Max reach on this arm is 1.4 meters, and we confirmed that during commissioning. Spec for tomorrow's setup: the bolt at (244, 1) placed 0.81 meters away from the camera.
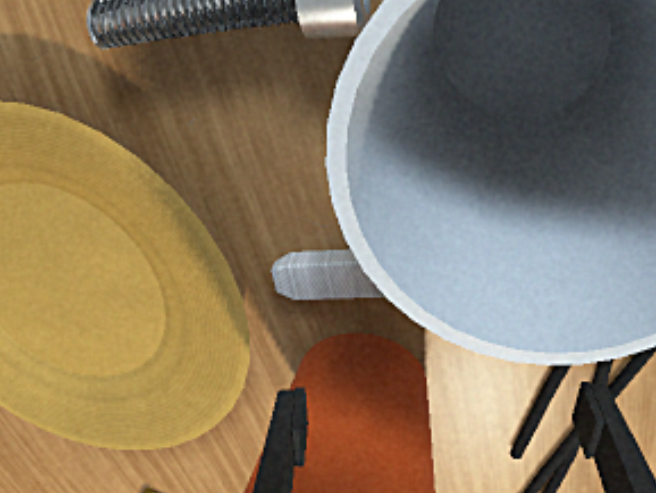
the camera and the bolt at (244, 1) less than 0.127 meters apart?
no
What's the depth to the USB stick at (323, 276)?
It's roughly 0.209 meters from the lens.
